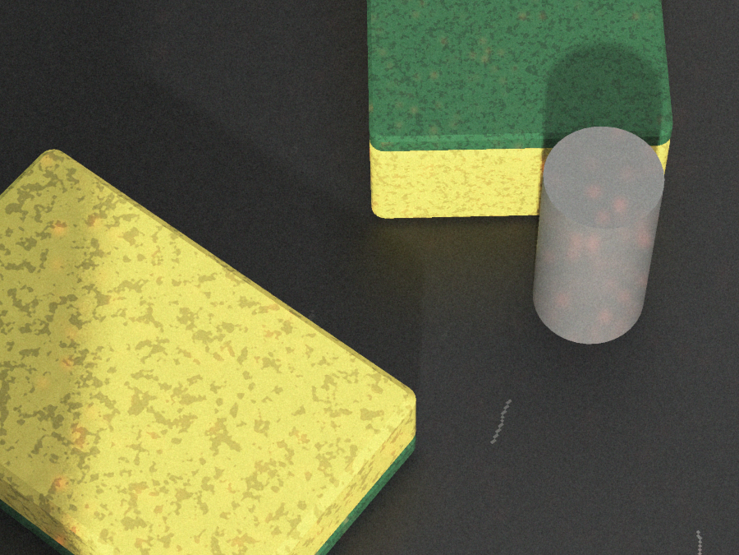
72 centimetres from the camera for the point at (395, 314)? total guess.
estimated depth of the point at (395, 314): 57.2 centimetres
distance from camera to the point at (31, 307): 54.5 centimetres
